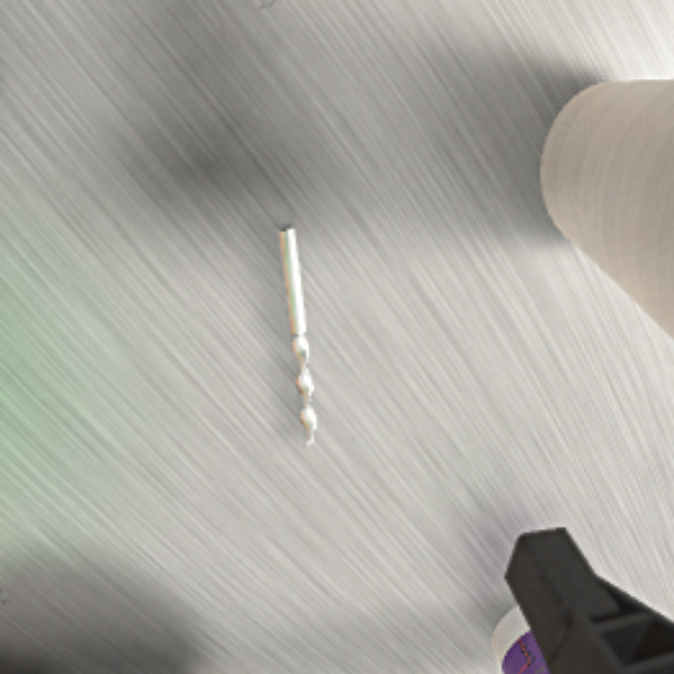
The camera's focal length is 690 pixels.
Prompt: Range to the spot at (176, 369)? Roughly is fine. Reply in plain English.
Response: The depth at the spot at (176, 369) is 20 centimetres.

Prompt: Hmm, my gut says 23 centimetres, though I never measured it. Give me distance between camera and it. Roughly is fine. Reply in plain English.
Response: Along the camera's viewing axis, the spot at (176, 369) is 20 centimetres out.

